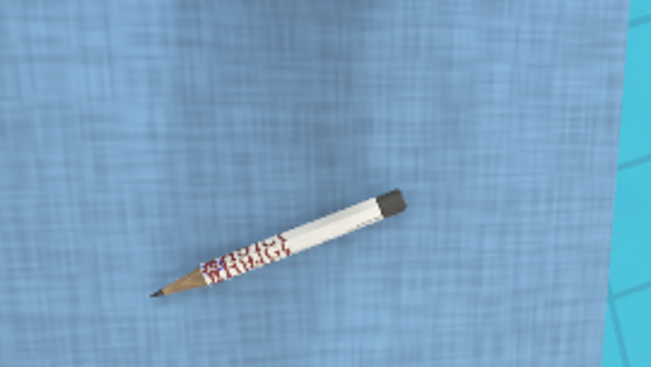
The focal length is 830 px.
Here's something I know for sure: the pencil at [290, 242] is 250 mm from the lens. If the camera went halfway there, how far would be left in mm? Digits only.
125
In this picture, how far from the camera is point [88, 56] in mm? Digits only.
243
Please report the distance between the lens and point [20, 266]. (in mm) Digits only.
255
